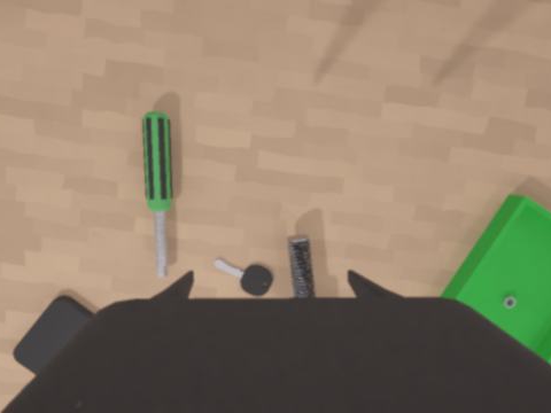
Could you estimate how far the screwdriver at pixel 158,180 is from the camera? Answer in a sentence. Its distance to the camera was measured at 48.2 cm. The stated value is 48.2 cm.
